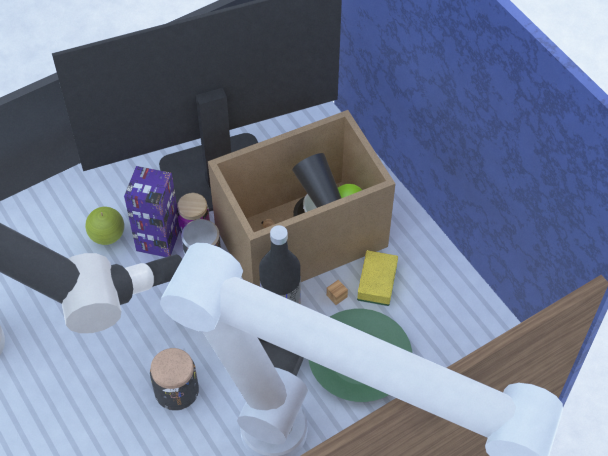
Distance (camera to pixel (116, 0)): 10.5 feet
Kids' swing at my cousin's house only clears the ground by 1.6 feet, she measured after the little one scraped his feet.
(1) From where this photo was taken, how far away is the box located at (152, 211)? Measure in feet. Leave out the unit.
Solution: 5.7
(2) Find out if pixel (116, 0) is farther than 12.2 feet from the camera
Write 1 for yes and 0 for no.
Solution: 0
